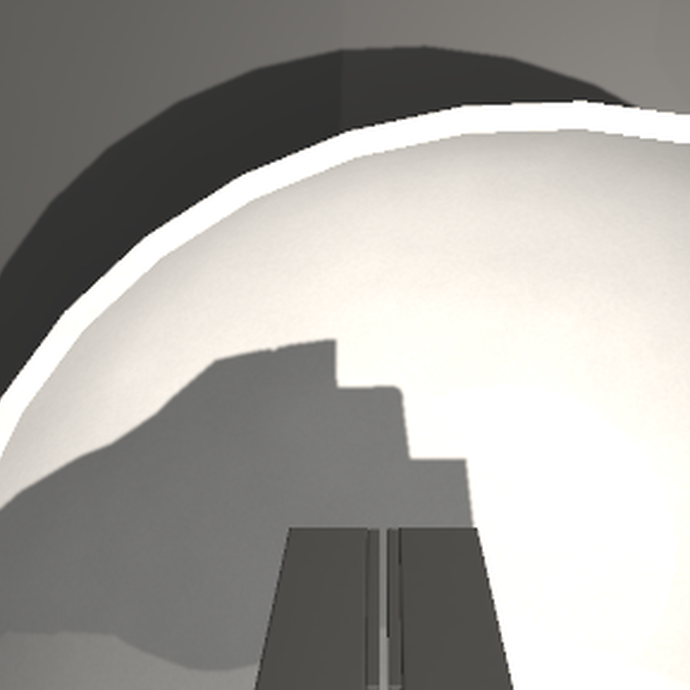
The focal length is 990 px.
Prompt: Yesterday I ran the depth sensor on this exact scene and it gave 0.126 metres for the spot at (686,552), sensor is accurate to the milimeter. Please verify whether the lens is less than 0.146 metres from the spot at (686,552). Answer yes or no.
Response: yes

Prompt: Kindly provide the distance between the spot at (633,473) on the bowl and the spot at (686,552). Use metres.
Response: 0.012 metres

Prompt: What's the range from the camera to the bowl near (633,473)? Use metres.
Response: 0.124 metres

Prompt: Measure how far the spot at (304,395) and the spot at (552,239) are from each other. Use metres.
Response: 0.036 metres

